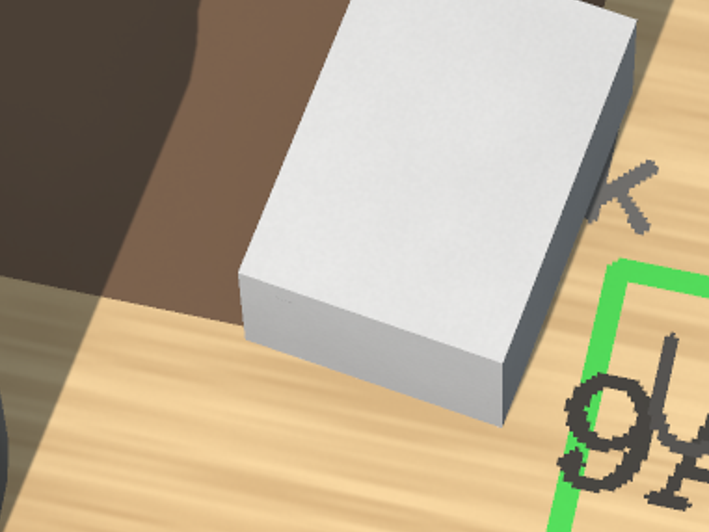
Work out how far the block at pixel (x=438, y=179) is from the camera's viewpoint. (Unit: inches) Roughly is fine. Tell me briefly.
About 32in from the camera.

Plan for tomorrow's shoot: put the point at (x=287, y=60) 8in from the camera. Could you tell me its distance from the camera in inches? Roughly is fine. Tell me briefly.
About 33in from the camera.

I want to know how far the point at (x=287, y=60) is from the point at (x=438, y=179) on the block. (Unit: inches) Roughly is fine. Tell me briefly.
2in

